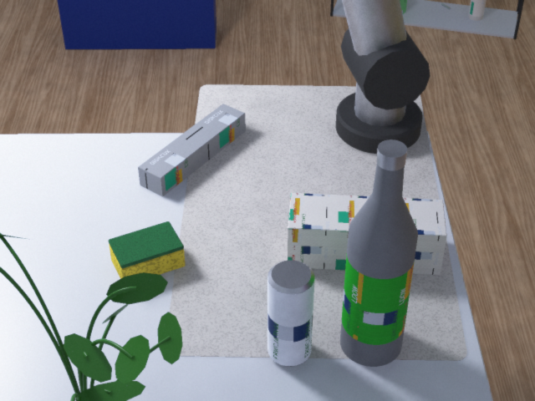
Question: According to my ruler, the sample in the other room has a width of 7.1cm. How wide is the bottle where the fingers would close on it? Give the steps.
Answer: Depth ≈ 101.6 cm
Edges: (347, 249), (414, 256)
Size in pixels = √((414 - 347)² + (256 - 249)²) = 67 px
Focal length ≈ 930 px
True size = depth × size in pixels / focal length = 101.6 × 67 / 930 = 7.3 cm
